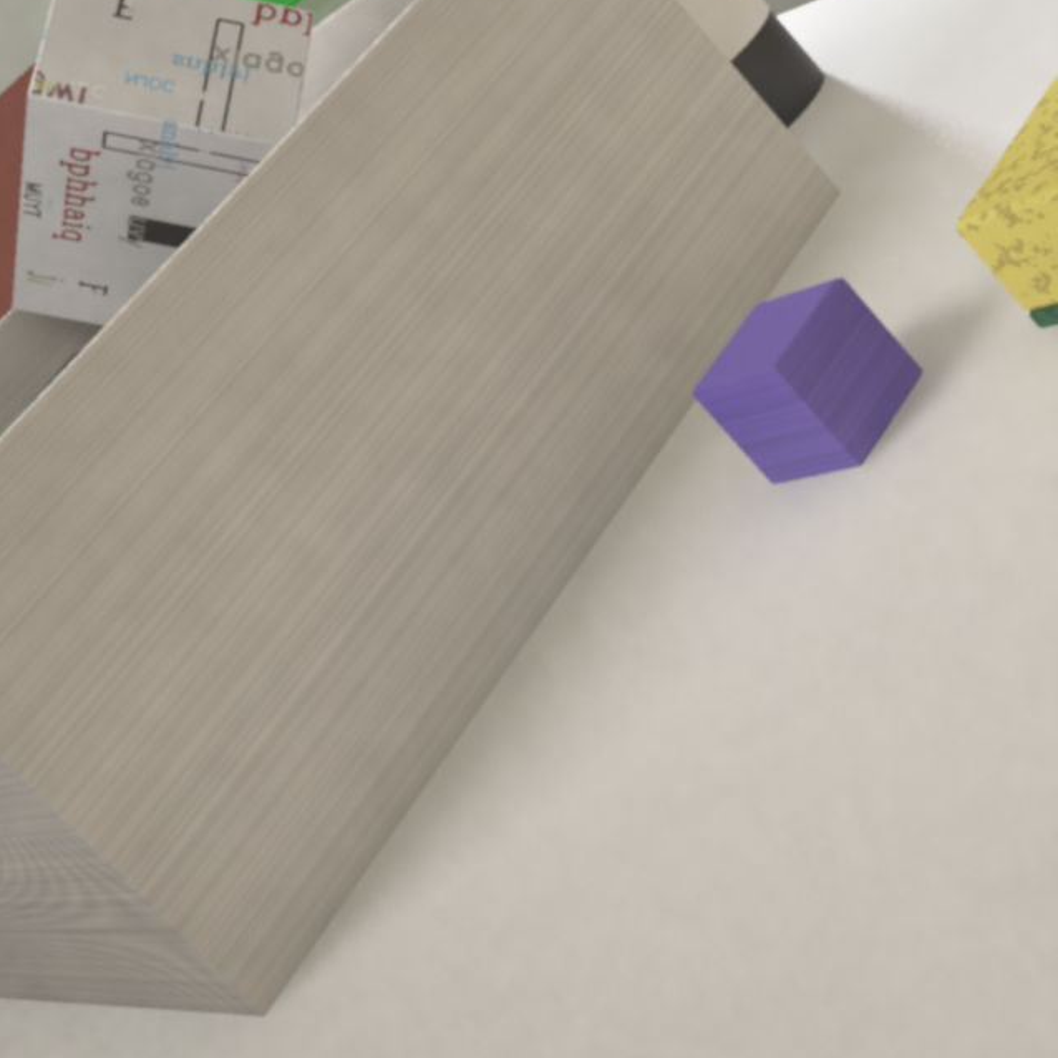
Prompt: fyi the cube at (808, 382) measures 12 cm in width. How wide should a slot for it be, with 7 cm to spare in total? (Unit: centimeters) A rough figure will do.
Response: 19

